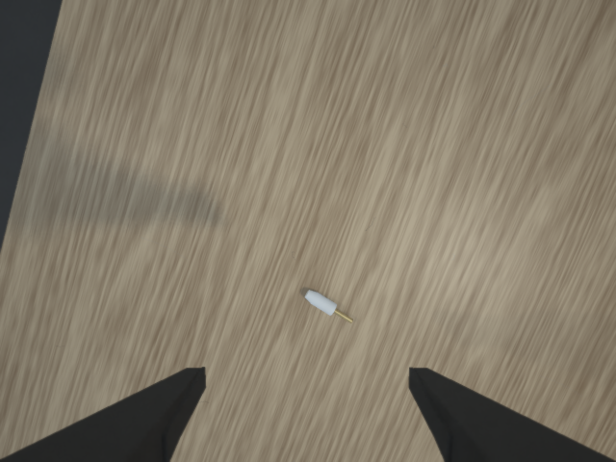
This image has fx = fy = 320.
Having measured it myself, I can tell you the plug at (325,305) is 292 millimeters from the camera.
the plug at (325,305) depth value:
292 millimeters
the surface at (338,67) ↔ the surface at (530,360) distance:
325 millimeters
